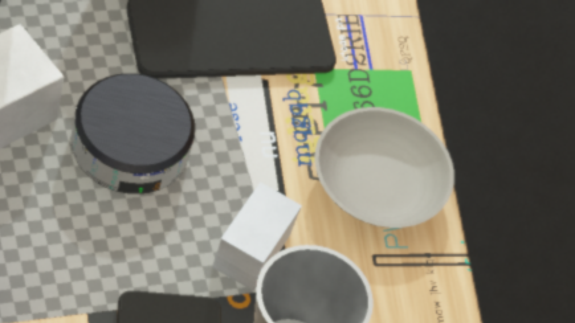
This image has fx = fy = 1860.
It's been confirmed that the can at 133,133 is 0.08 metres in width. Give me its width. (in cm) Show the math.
Physical span = 8.0 cm, as given
So the width is 8.0 cm.
